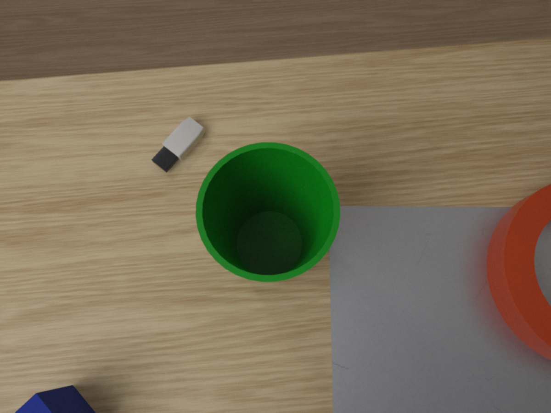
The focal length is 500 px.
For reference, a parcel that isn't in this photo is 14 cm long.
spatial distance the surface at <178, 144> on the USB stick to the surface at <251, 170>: 8 cm
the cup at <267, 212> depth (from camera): 31 cm
